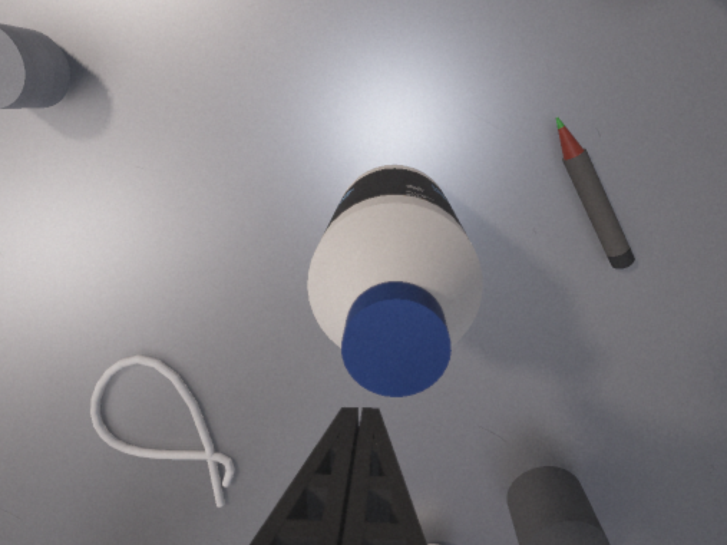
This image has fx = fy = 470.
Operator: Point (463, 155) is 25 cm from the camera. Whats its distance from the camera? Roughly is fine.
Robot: 25 cm
